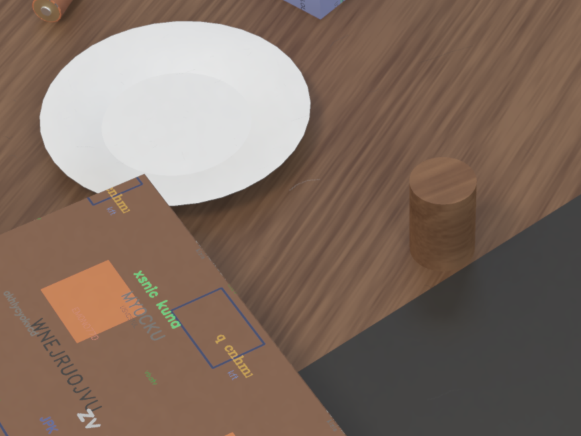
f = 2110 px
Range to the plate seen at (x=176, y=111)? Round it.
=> 1.16 metres
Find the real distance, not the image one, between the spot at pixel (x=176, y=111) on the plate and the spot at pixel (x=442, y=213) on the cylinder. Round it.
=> 0.19 metres
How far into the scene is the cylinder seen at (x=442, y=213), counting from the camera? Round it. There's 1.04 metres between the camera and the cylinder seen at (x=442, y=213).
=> 1.04 metres
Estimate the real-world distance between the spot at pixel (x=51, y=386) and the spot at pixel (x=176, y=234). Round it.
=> 0.11 metres
